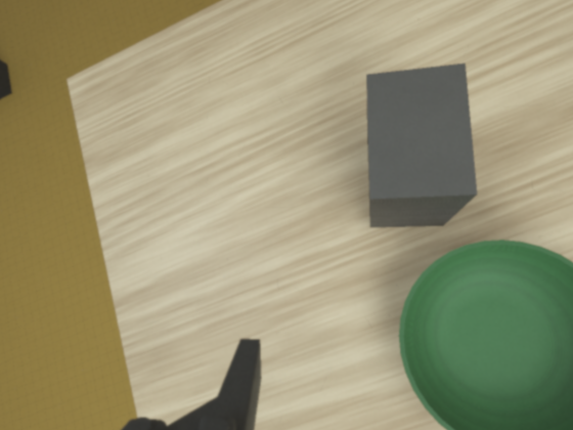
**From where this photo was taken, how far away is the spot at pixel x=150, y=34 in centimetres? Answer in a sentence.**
The distance between the lens and the spot at pixel x=150, y=34 is 128 centimetres.

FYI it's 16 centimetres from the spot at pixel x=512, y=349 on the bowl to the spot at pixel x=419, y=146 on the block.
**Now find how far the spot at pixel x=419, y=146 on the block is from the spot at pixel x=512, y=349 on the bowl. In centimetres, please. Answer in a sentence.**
Taking depth into account, the spot at pixel x=512, y=349 on the bowl and the spot at pixel x=419, y=146 on the block are 16 centimetres apart.

